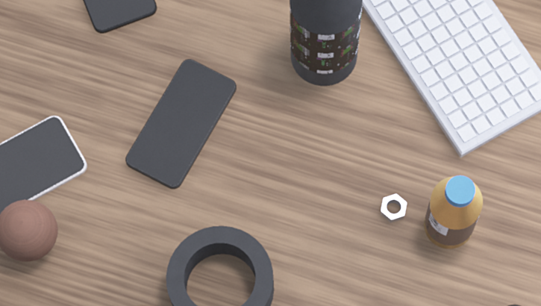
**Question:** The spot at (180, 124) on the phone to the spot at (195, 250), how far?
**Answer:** approx. 0.16 m

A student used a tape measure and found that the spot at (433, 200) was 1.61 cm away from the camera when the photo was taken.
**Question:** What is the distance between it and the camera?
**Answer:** That 1.61 cm doesn't fit this picture. I'd estimate 1.61 m.

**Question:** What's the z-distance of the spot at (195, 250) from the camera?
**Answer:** approx. 1.65 m

